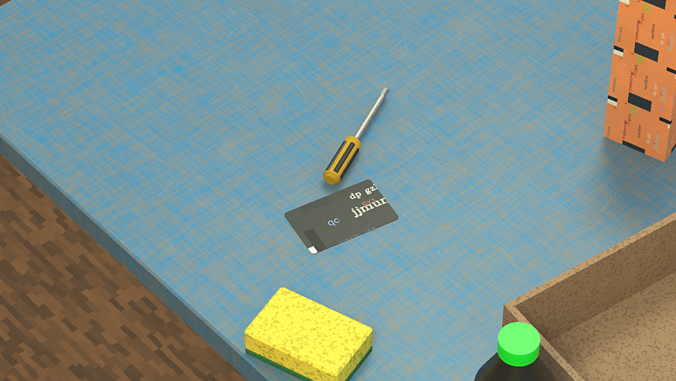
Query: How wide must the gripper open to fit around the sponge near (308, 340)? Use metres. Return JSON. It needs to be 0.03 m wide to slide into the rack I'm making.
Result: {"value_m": 0.06}
